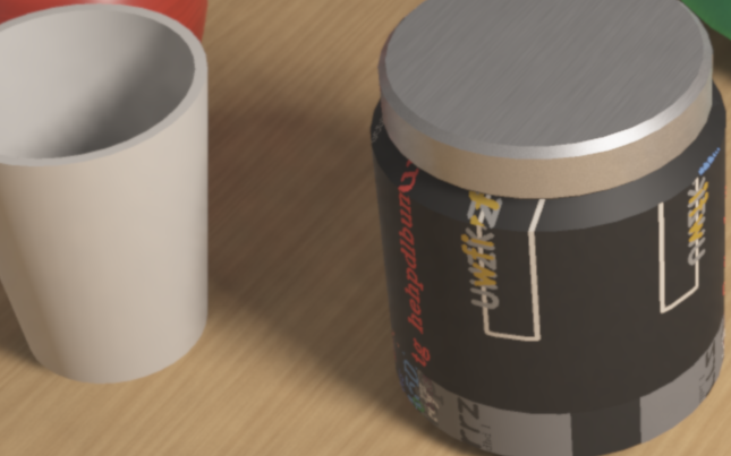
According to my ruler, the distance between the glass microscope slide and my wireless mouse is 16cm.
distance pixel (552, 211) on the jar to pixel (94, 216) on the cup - 12cm
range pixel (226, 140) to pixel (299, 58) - 5cm
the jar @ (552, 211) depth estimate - 53cm
